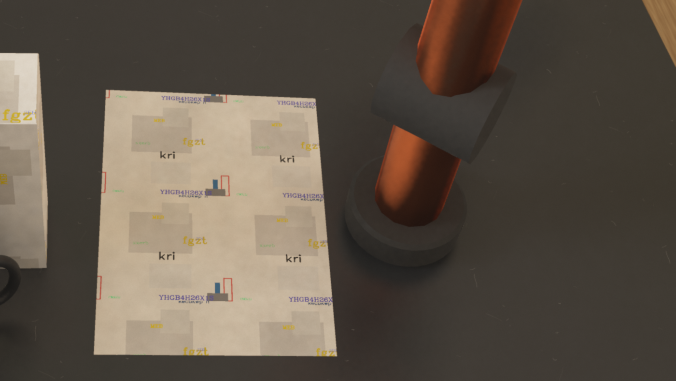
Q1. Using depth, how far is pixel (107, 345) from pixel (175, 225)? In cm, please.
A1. 14 cm

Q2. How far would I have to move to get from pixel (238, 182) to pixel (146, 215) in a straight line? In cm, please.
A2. 10 cm

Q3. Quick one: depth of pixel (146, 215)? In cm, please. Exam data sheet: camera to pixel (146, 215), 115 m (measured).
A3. 115 m can't be right. It looks like about 115 cm.

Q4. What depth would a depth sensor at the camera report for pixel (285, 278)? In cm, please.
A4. 113 cm

